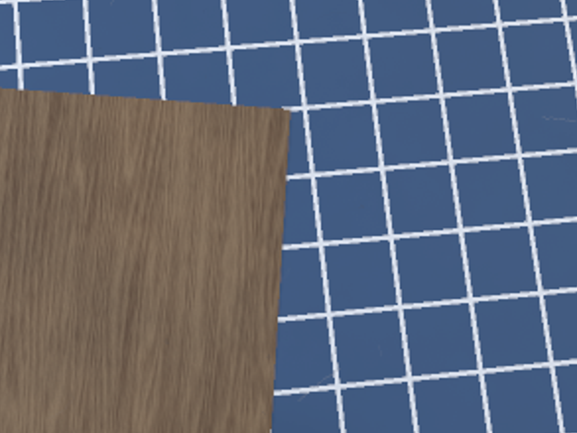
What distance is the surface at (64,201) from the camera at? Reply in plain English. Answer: Measured from the camera, the surface at (64,201) is 45.3cm away.
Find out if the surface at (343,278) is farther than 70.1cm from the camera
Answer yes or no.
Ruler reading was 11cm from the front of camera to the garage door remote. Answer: No
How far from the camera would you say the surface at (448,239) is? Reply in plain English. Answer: The camera is separated from the surface at (448,239) by 46.3cm.
